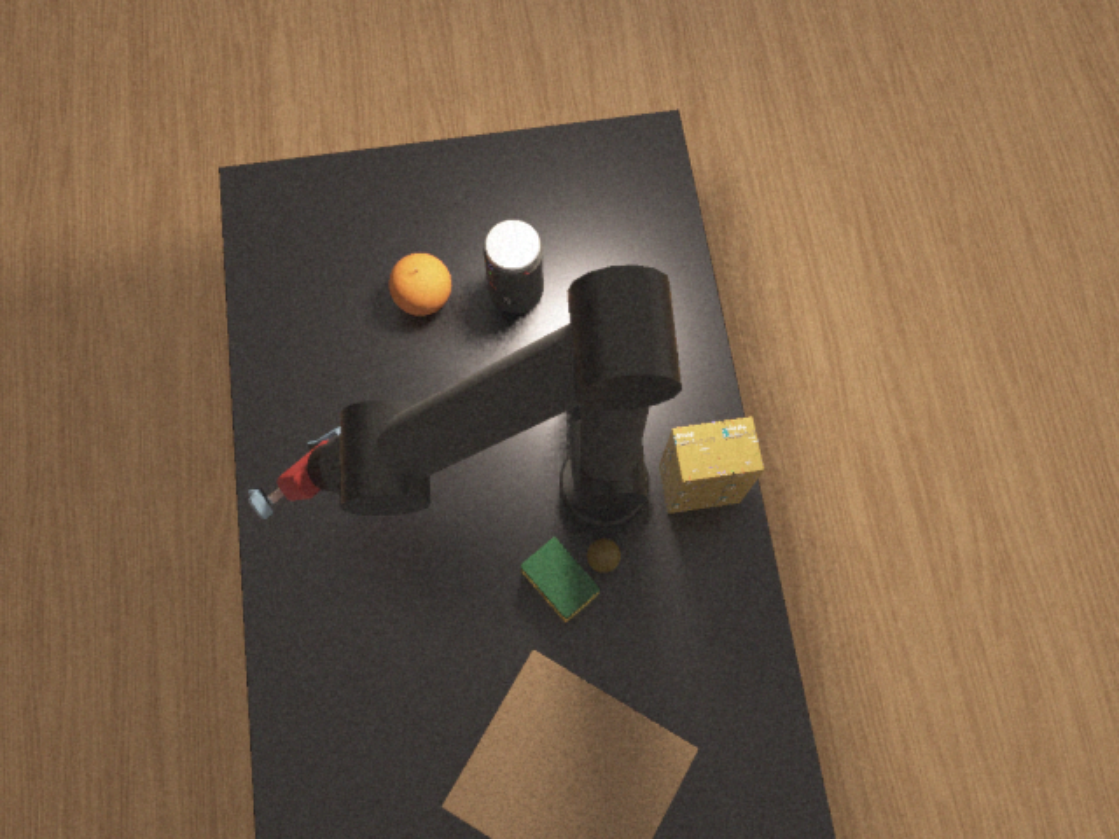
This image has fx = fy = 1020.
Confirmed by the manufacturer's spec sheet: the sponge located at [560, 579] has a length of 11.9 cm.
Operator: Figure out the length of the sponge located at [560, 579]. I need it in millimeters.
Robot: 119 mm
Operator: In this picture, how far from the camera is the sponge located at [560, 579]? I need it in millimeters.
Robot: 1750 mm
